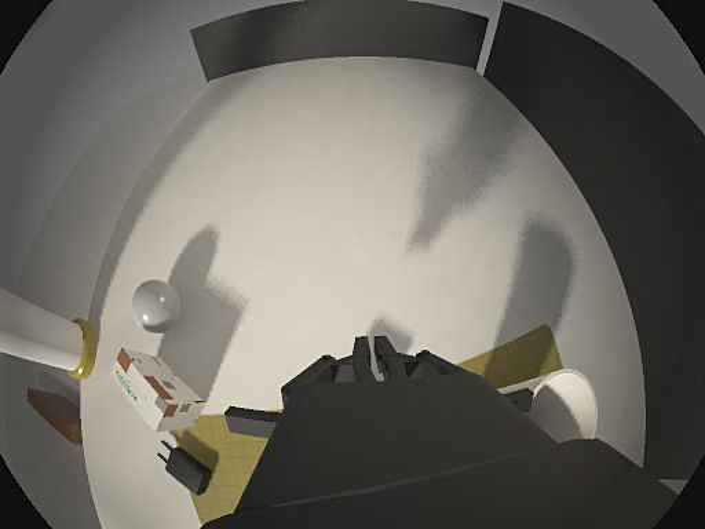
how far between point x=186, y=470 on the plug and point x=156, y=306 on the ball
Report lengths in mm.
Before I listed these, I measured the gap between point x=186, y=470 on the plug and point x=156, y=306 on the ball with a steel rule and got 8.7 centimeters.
87
